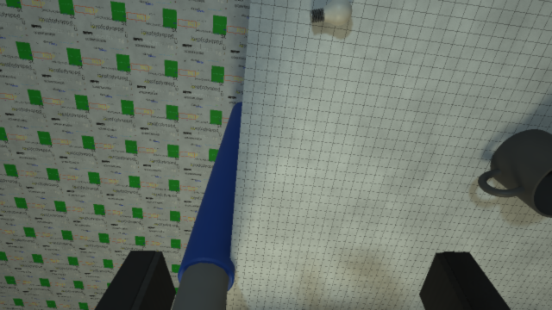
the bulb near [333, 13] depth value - 315 mm
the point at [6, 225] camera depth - 1436 mm
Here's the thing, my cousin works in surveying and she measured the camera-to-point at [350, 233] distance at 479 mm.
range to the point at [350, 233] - 479 mm
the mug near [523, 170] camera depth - 372 mm
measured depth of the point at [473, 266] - 88 mm
